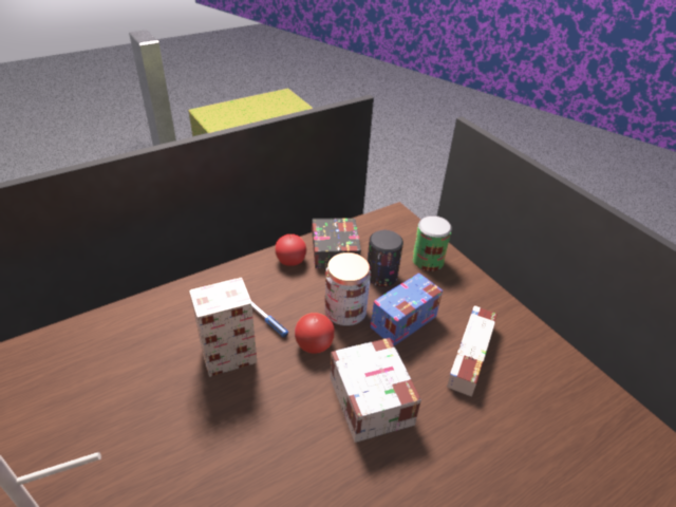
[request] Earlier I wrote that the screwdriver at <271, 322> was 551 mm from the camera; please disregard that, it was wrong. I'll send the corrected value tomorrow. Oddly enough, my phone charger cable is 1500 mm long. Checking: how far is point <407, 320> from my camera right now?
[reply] Point <407, 320> sits 1030 mm from the camera.
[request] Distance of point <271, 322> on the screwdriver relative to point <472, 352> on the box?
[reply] The direct distance between point <472, 352> on the box and point <271, 322> on the screwdriver works out to 397 mm.
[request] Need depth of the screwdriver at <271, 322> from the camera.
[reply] Seen from the camera, the screwdriver at <271, 322> lies at a depth of 1064 mm.
